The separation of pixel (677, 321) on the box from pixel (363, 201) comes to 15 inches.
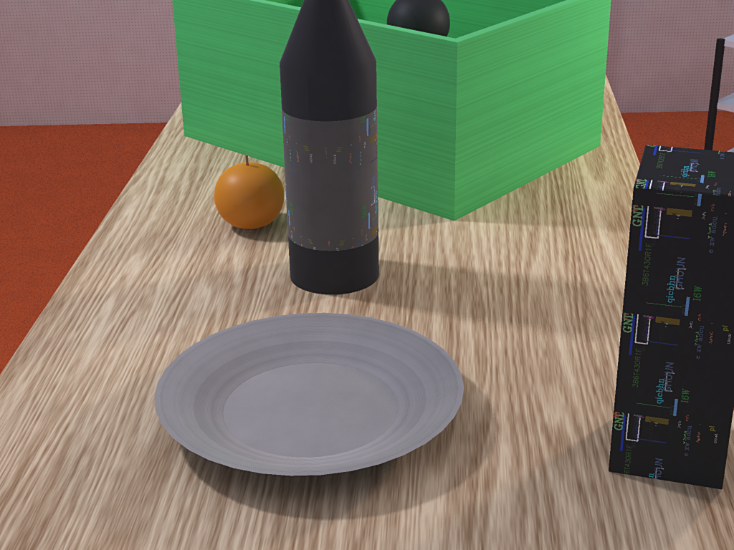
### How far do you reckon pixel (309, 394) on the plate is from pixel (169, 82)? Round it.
149 inches

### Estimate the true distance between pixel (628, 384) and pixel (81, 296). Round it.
22 inches

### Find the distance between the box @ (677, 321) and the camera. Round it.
32 inches

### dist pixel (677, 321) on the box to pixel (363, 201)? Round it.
15 inches

